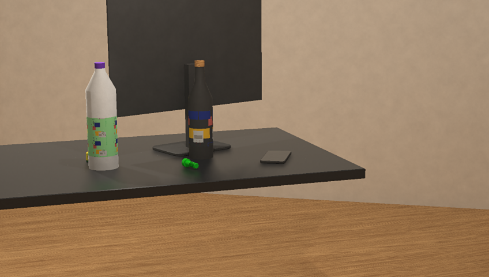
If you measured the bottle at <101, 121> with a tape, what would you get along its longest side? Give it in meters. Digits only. 0.31
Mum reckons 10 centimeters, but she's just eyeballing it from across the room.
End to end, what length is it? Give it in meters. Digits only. 0.31
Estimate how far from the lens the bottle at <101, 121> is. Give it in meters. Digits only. 2.47
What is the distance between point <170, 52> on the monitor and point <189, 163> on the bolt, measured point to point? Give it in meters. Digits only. 0.4
